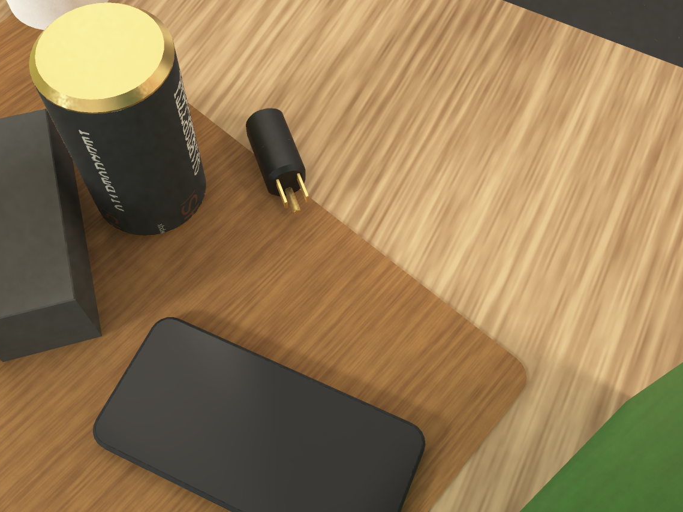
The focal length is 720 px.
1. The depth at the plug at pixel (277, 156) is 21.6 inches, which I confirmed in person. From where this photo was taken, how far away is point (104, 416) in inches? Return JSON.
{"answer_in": 19}
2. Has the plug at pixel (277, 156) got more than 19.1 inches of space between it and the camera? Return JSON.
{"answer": true}
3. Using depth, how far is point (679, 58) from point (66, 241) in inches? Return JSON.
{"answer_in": 84.4}
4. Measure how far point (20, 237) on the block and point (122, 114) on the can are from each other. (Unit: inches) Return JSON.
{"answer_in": 4.8}
